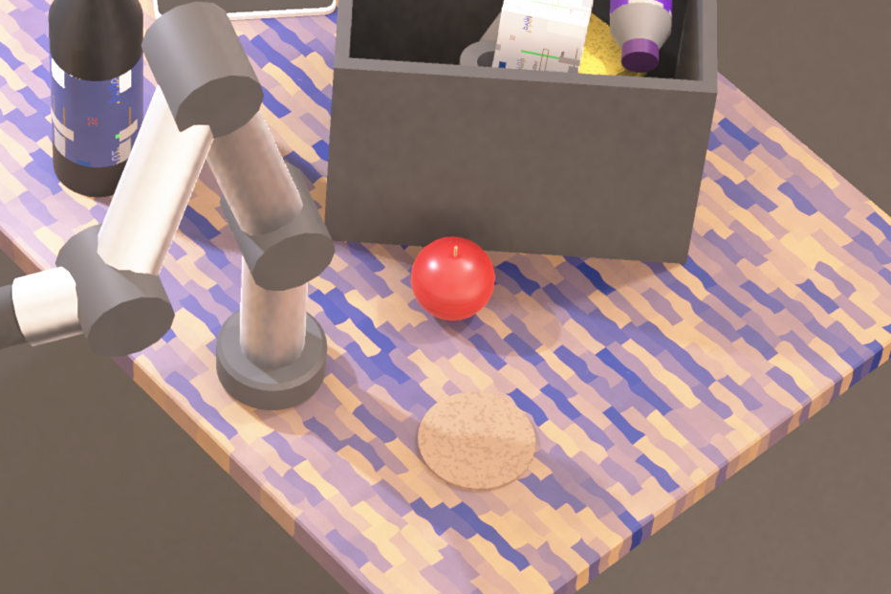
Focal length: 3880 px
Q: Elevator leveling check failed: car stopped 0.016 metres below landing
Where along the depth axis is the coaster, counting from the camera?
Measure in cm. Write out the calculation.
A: Actual span: about 9.3 cm
Endpoints: (418, 441), (534, 441)
Span in the image = 534 - 418 = 116 px
Depth = focal length * actual span / span in the image = 3880 * 9.3 / 116 = 311.1 cm
